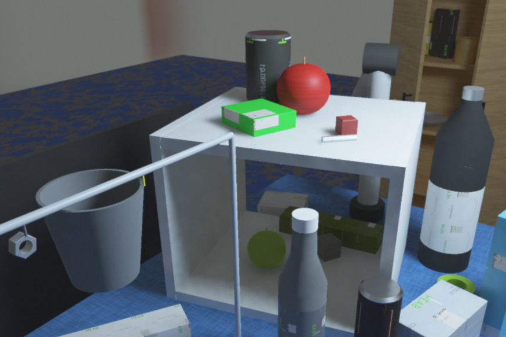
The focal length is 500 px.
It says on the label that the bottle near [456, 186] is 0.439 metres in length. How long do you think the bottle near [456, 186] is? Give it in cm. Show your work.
True span: about 43.9 cm (from the question)
Answer: 43.9 cm
